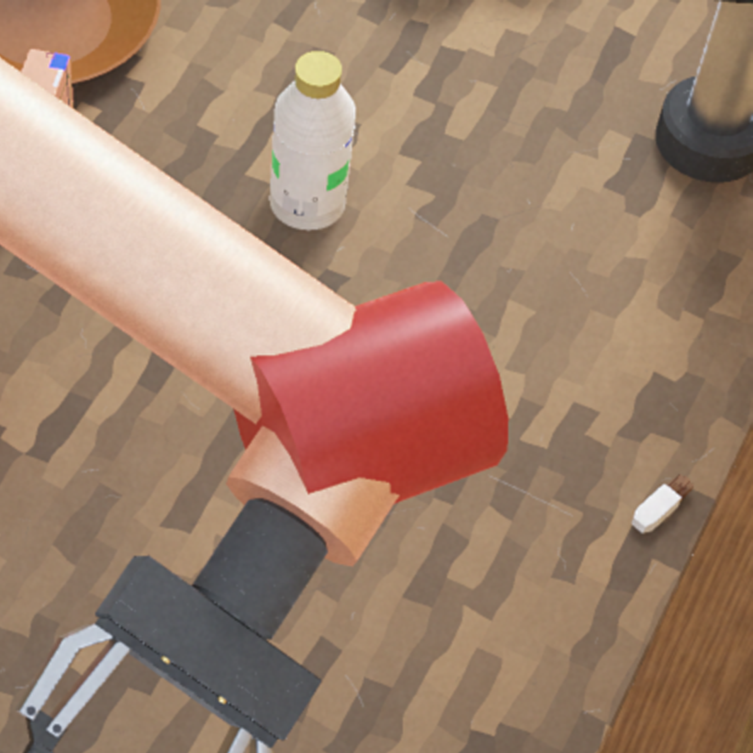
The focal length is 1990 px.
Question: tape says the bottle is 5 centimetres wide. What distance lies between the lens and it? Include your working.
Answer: Actual size ≈ 5.0 cm, as given
Endpoints: (274, 138), (351, 142)
Size in the image = √((351 - 274)² + (142 - 138)²) = 77 px
Distance = focal length × actual size / size in the image = 1990 × 5.0 / 77 = 129.2 cm
